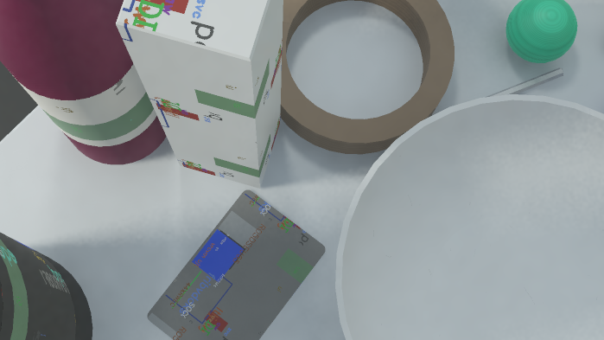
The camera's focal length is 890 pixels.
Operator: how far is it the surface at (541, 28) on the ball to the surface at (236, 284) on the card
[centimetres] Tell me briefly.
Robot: They're about 20.6 cm apart.
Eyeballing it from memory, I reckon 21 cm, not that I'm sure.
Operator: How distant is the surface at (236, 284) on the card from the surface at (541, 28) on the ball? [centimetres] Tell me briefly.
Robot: ~20.6 cm
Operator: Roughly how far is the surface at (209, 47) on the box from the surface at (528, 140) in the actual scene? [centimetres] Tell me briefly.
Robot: It's about 23 cm.
